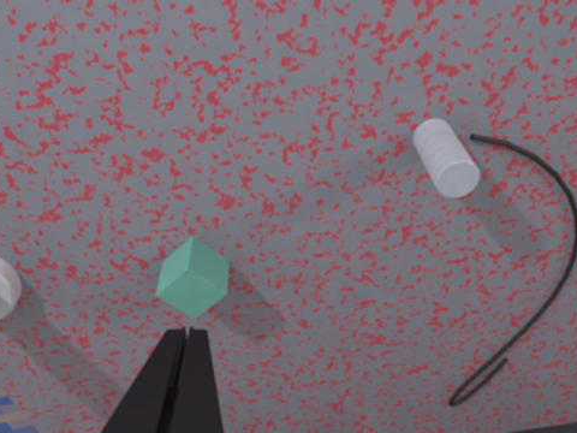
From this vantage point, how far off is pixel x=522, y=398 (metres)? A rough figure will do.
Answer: approx. 0.71 metres
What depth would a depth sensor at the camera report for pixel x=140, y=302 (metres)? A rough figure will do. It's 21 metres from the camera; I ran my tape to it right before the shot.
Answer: That 21 metres doesn't fit this picture. I'd estimate 0.57 metres.
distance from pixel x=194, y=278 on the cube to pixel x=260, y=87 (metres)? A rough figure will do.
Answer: approx. 0.19 metres
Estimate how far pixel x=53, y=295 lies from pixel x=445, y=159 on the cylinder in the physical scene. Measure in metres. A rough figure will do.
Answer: approx. 0.42 metres
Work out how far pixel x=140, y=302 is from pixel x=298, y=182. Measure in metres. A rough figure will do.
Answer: approx. 0.23 metres
